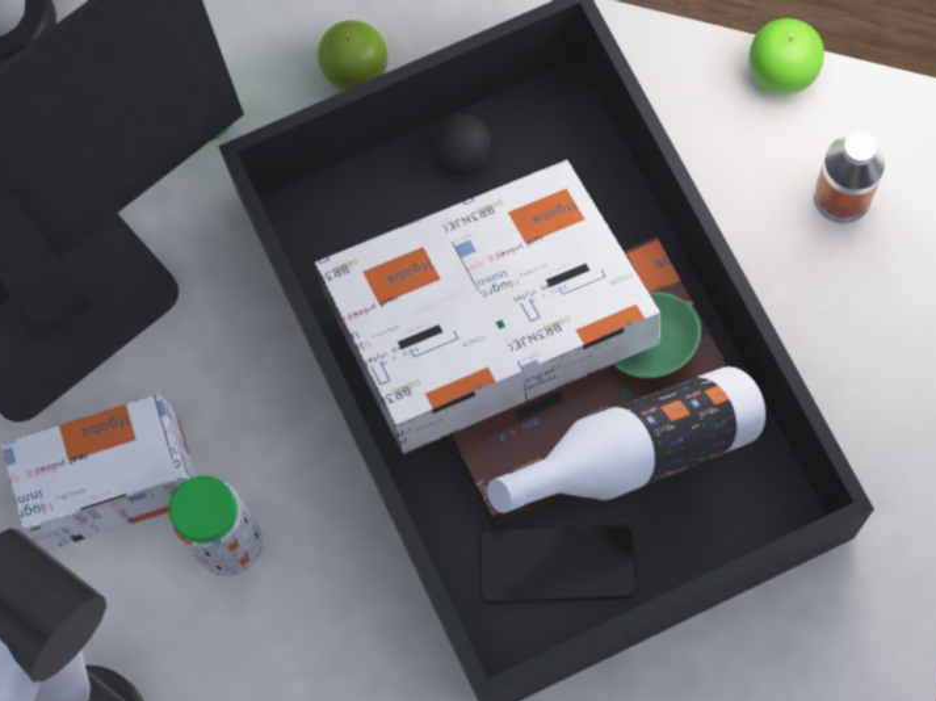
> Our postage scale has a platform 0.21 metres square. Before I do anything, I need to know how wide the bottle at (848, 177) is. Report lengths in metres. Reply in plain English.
I'd estimate 0.06 metres.
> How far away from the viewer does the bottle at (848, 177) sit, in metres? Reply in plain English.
Close to 1.82 metres.
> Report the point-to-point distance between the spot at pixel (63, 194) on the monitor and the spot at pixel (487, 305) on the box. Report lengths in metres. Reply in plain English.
It's about 0.41 metres.
